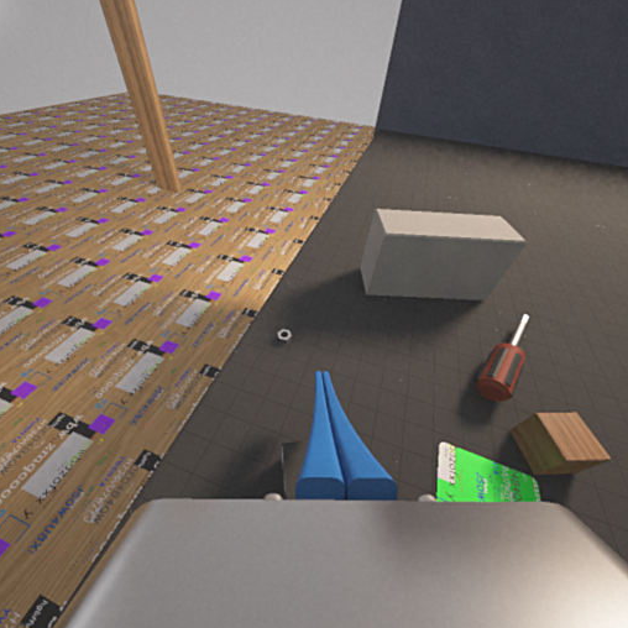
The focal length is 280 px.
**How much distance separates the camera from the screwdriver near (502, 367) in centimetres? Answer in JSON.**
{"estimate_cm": 19.5}

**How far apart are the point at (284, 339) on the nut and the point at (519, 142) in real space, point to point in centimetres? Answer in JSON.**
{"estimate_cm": 78.8}

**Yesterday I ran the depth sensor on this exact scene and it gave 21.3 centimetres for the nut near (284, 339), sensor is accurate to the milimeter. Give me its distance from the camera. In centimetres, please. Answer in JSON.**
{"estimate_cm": 21.3}

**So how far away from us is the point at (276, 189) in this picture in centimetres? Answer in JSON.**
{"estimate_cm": 214.7}

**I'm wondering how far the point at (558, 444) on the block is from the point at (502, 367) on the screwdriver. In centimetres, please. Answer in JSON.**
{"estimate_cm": 5.2}

